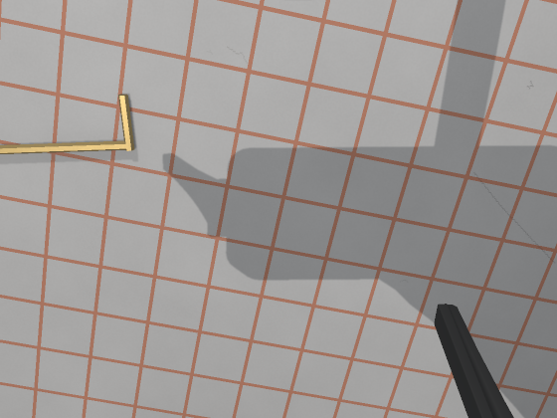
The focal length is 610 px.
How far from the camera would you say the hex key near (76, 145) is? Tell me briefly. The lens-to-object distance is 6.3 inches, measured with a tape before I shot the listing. 6.3 inches.
